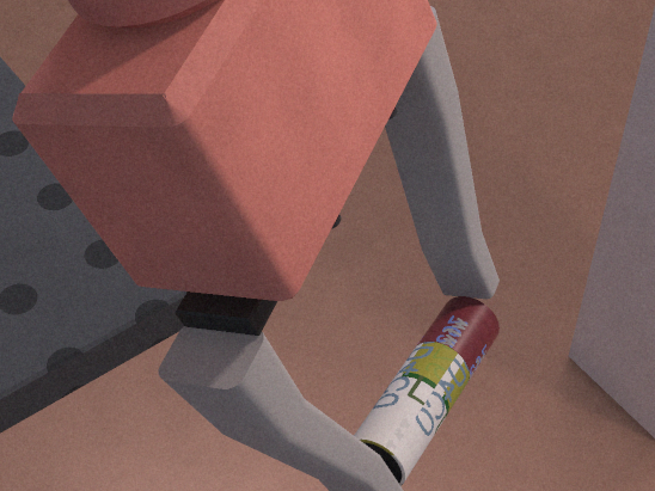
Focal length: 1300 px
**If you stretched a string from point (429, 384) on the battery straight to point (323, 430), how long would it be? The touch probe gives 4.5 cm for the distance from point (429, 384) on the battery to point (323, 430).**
4.5 cm.

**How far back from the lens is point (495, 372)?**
132.5 cm.

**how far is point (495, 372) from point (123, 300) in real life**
85.6 cm.

